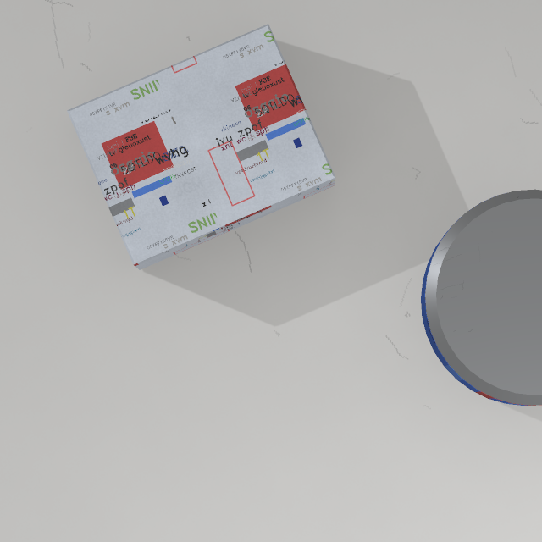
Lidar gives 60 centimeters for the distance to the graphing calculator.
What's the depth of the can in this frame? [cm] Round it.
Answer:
72 centimeters
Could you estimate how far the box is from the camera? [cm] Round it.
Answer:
73 centimeters
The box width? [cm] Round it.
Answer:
9 centimeters
